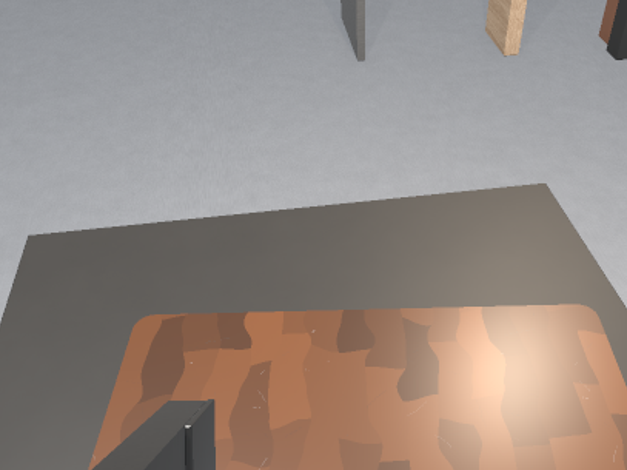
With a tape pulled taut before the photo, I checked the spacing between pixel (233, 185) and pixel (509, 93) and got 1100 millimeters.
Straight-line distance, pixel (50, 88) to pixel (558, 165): 1832 millimeters.
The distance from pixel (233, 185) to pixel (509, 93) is 1100 millimeters.
